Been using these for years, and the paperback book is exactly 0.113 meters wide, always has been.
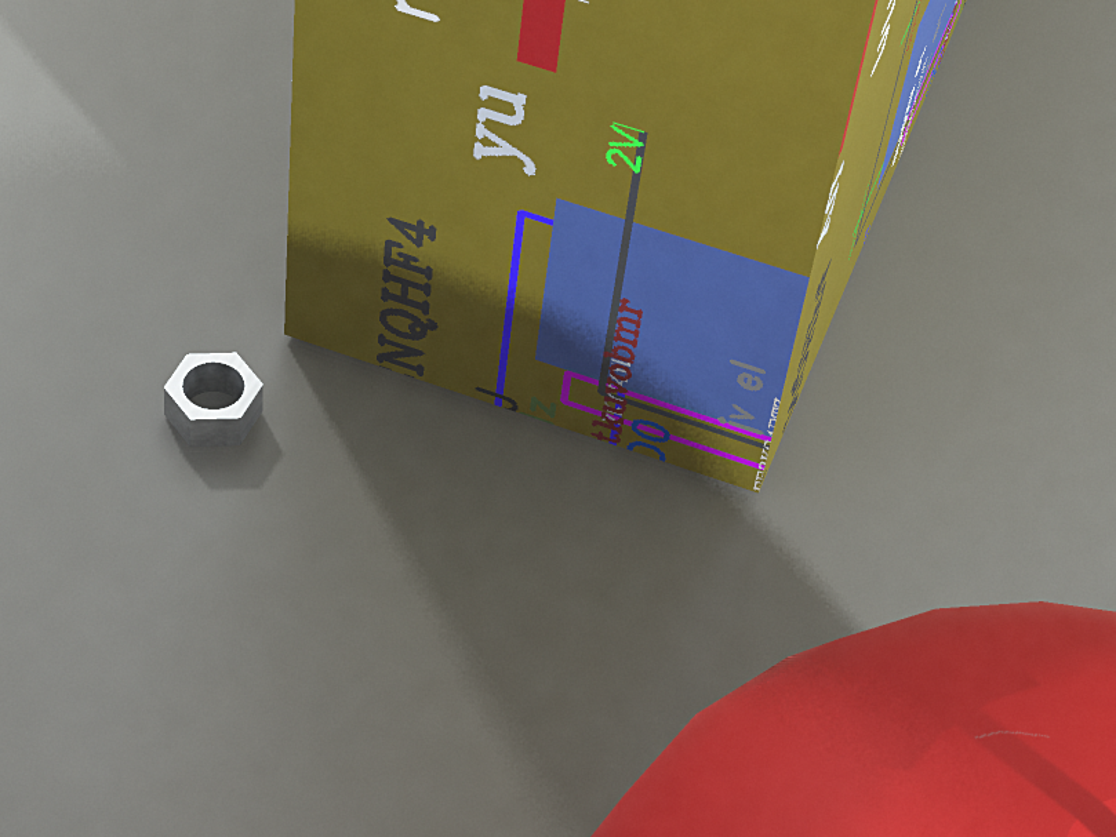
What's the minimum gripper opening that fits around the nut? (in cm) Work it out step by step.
Depth ≈ 32.8 cm
Edges: (164, 399), (261, 399)
Size in pixels = 261 - 164 = 97 px
Focal length ≈ 2950 px
Actual size = depth × size in pixels / focal length = 32.8 × 97 / 2950 = 1.1 cm
